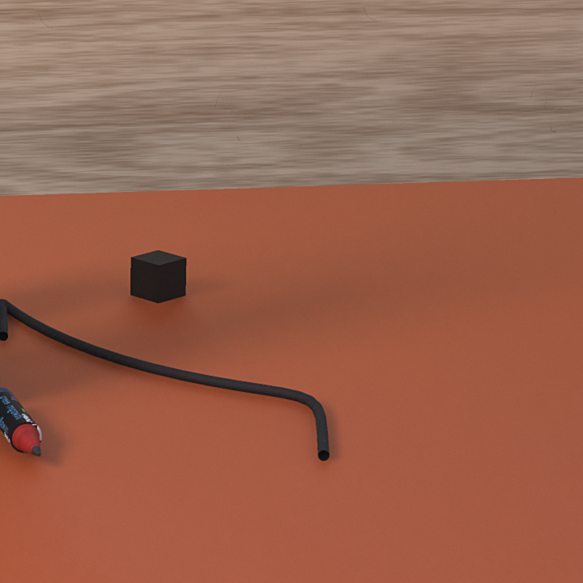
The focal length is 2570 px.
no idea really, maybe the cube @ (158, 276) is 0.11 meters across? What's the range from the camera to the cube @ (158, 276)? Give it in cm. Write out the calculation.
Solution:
Physical size ≈ 3.8 cm
Edges: (130, 276), (185, 276)
Size in pixels = 185 − 130 = 55 px
Distance from the camera = focal length × physical size ÷ size in pixels = 2570 × 3.8 ÷ 55 = 177.6 cm
